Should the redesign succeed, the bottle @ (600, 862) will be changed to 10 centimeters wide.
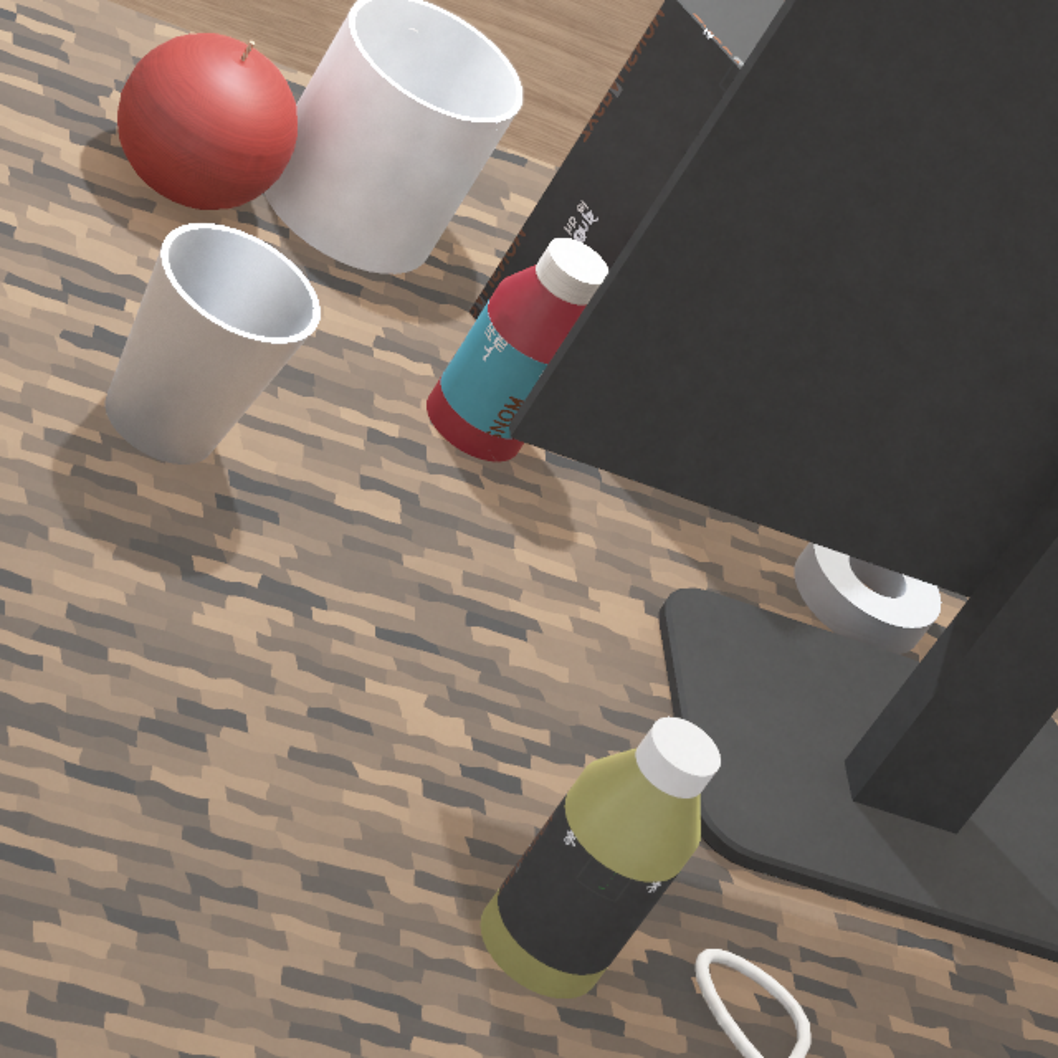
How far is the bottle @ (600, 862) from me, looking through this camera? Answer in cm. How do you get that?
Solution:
True span ~ 5.2 cm
Edges: (553, 813), (661, 895)
Apparent span = sqrt((661 - 553)**2 + (895 - 813)**2) = 136 px
Focal length ~ 3800 px
Depth = focal length * true span / apparent span = 3800 * 5.2 / 136 = 145.3 cm
